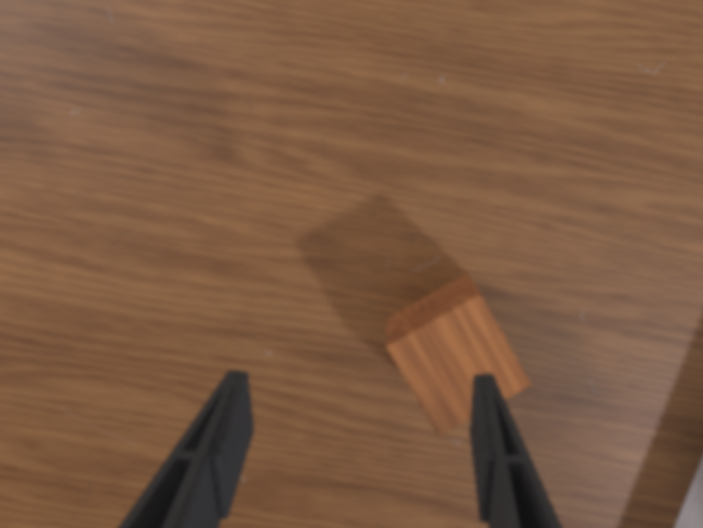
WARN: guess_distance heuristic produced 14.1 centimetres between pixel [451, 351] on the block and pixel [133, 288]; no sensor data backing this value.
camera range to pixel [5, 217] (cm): 22.8
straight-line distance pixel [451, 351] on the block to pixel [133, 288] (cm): 11.2
